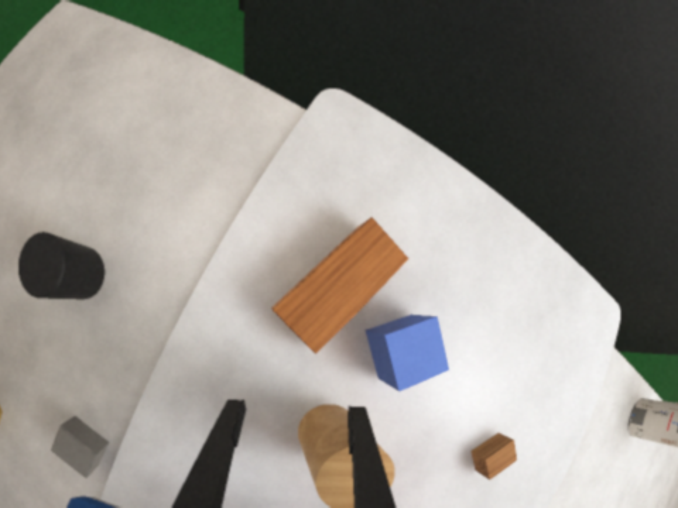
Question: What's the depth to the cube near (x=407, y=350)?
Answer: 6.8 in.

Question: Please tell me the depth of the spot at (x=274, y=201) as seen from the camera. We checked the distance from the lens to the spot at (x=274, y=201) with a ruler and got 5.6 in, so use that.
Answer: 5.6 in.

